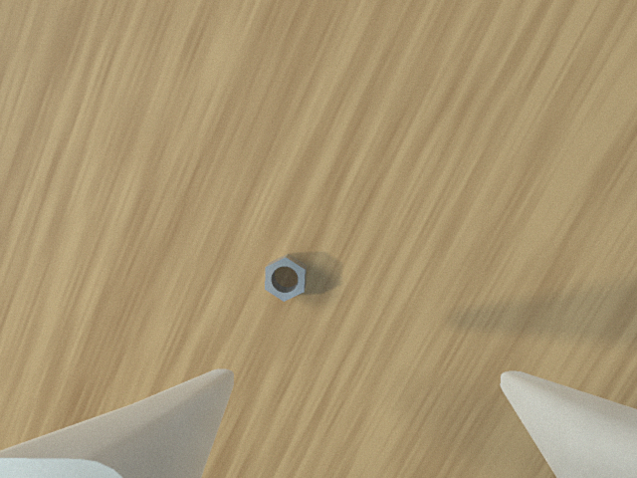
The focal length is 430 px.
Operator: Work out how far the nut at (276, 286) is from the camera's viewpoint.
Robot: around 14.2 centimeters
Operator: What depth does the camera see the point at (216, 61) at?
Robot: around 13.5 centimeters
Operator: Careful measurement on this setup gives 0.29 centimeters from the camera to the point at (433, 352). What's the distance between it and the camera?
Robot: Roughly 14.6 centimeters. The 0.29 centimeters figure must have the wrong number or unit.
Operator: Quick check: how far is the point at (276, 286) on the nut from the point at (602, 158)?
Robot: around 11 centimeters
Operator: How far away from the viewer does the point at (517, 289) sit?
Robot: around 14.1 centimeters
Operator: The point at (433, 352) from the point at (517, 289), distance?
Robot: around 3.5 centimeters
